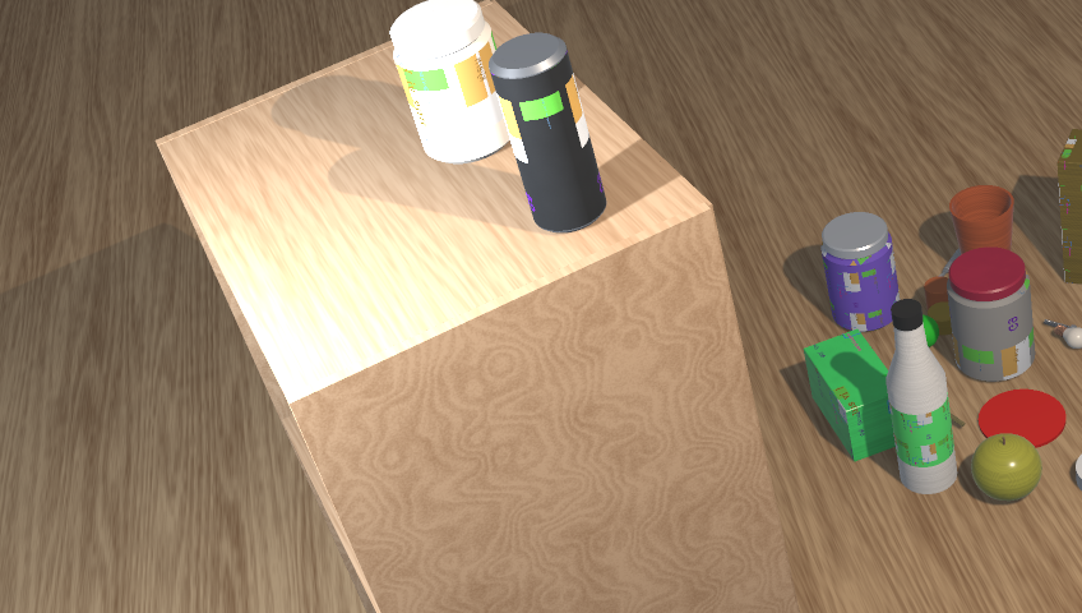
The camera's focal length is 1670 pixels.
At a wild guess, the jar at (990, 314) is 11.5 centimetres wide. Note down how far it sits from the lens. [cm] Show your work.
True size ≈ 8.5 cm
Edge pixels: (951, 318), (1031, 309)
Apparent size = sqrt((1031 - 951)^2 + (318 - 309)^2) = 81 px
Depth = focal length * true size / apparent size = 1670 * 8.5 / 81 = 175.2 cm
